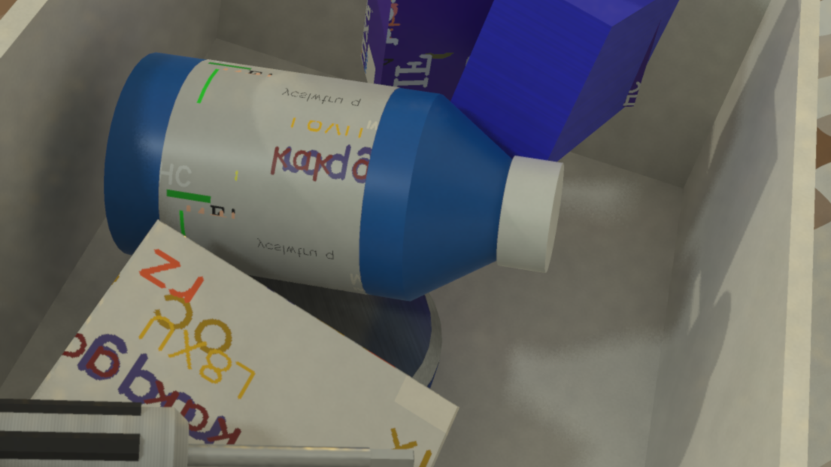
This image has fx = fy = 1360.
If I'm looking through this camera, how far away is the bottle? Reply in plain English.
The bottle is at a depth of 345 mm.

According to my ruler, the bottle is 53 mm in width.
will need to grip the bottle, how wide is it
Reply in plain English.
The width across the bottle works out to 53 mm.

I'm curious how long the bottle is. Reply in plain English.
The span of the bottle along its longest direction is 113 mm.

